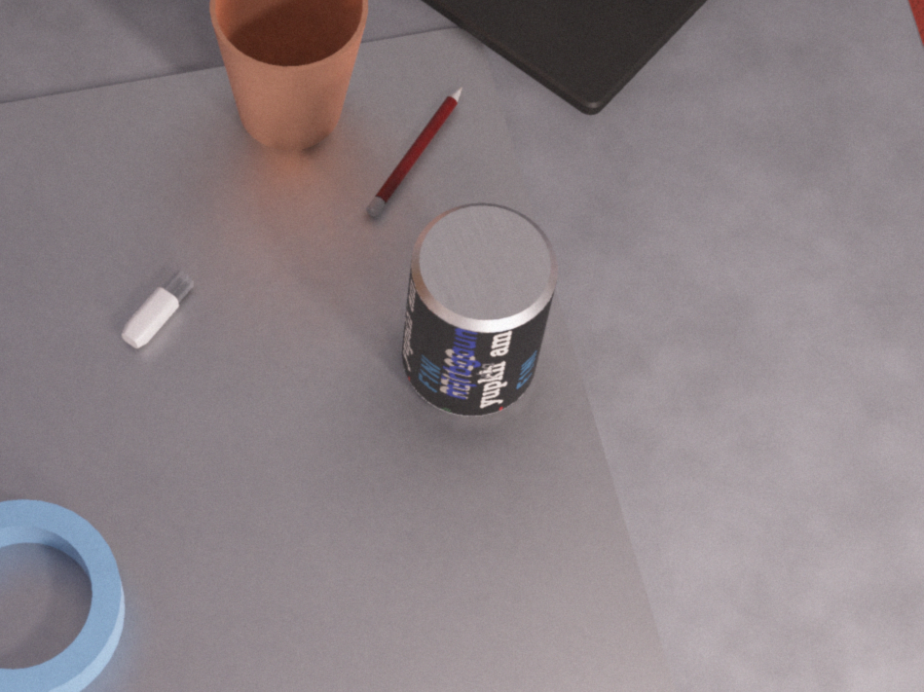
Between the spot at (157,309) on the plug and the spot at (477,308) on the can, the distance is 199 mm.
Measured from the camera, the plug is 1107 mm away.
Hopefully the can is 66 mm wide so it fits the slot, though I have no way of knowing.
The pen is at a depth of 1160 mm.
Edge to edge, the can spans 72 mm.
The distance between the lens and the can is 997 mm.
